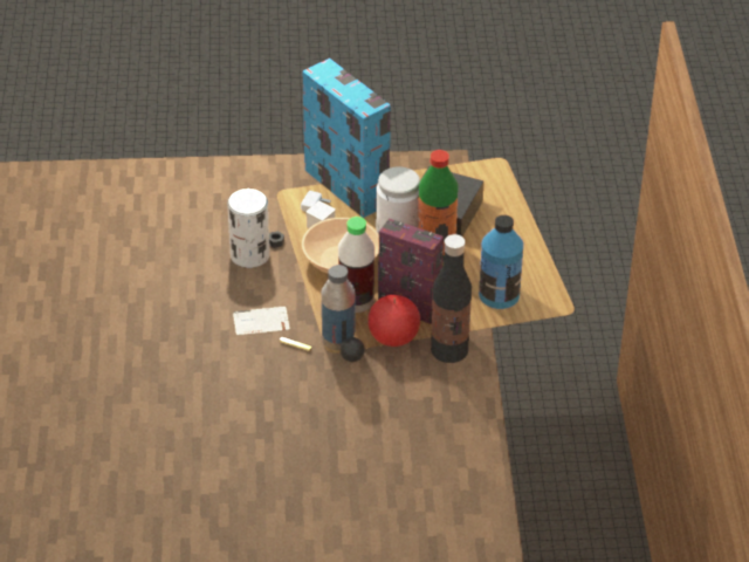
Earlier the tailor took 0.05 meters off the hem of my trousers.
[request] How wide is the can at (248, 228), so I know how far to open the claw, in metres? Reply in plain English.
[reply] The can at (248, 228) has a width of 0.06 meters.
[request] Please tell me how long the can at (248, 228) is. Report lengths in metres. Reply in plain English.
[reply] The span of the can at (248, 228) along its longest direction is 0.13 meters.
